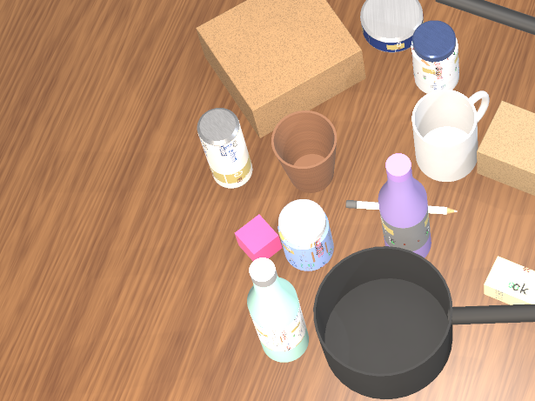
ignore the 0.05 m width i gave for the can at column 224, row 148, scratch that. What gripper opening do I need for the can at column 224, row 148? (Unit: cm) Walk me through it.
Depth ≈ 220.9 cm
Edge pixels: (205, 154), (244, 141)
Size in the image = √((244 - 205)² + (154 - 141)²) = 41 px
Focal length ≈ 1750 px
True size = depth × size in the image / focal length = 220.9 × 41 / 1750 = 5.2 cm
